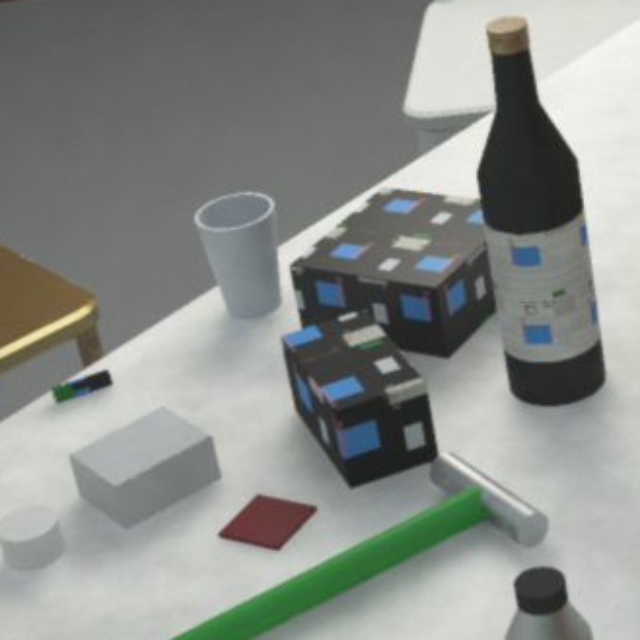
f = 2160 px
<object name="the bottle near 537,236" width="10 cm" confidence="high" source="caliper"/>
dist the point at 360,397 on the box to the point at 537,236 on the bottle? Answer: 24 cm
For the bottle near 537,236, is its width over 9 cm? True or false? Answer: true
